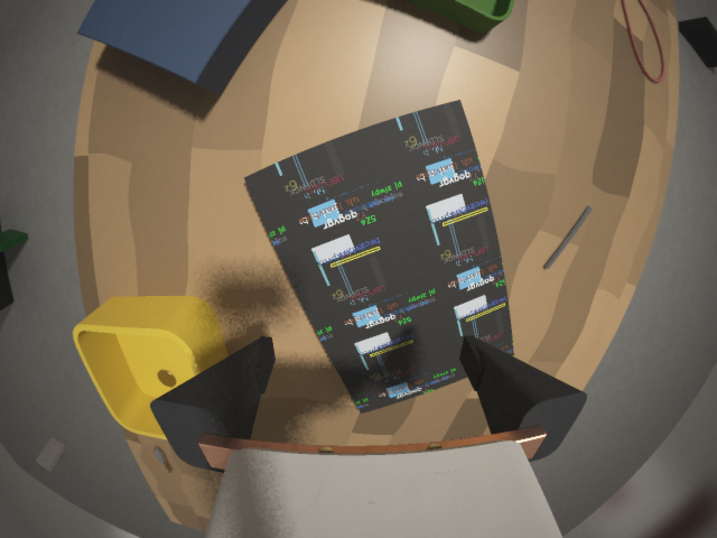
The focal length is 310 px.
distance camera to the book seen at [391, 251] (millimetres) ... 199
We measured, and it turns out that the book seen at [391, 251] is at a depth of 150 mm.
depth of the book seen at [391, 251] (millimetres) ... 150
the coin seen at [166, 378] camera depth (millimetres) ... 177
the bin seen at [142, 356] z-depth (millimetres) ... 172
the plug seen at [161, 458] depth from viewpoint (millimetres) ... 209
